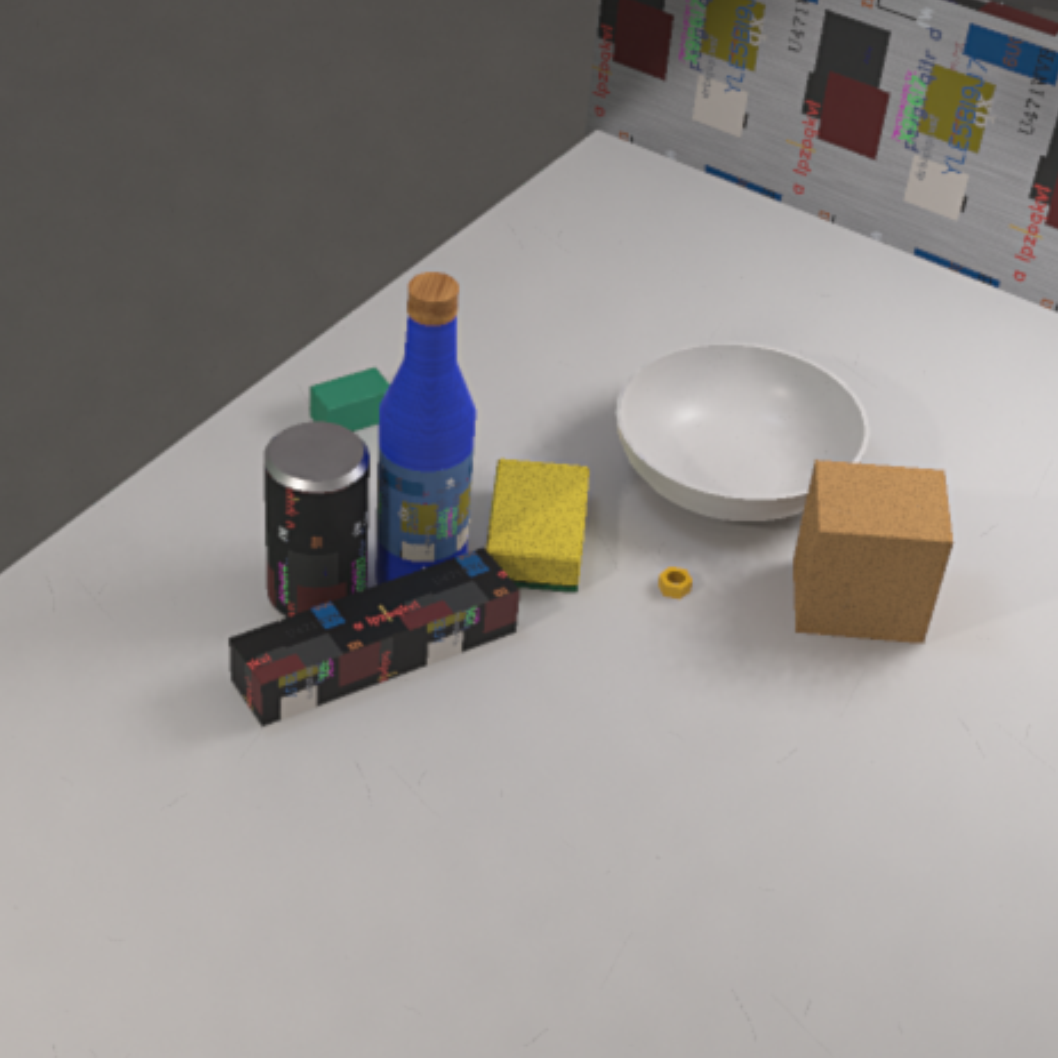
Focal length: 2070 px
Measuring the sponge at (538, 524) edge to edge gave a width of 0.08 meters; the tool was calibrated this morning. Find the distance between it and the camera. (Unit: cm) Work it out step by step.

True size = 8.0 cm (your figure)
Edge pixels: (490, 520), (583, 530)
Apparent size = sqrt((583 - 490)^2 + (530 - 520)^2) = 94 px
Distance = focal length * true size / apparent size = 2070 * 8.0 / 94 = 176.2 cm
